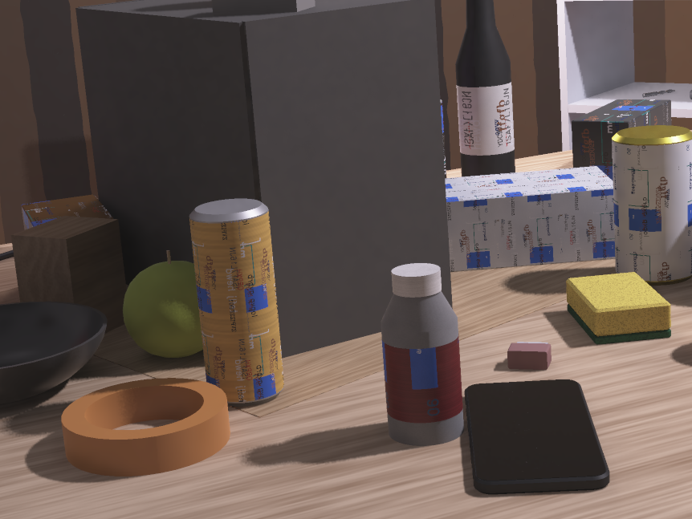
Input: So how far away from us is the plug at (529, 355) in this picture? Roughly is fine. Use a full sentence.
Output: Measured from the camera, the plug at (529, 355) is 0.96 m away.
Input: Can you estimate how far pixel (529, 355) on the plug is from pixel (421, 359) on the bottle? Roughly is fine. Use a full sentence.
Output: The straight-line distance between pixel (421, 359) on the bottle and pixel (529, 355) on the plug is 0.15 m.
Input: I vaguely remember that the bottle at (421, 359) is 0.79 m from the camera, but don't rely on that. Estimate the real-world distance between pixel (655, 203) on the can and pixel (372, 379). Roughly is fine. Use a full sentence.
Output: The 3D distance between pixel (655, 203) on the can and pixel (372, 379) comes to 0.3 m.
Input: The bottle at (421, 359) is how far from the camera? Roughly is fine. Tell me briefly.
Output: The bottle at (421, 359) sits 0.83 m from the camera.
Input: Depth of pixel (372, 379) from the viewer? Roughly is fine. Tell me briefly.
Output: The camera sees pixel (372, 379) at a depth of 0.96 m.
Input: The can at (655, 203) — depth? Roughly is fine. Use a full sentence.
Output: Measured from the camera, the can at (655, 203) is 1.1 m away.
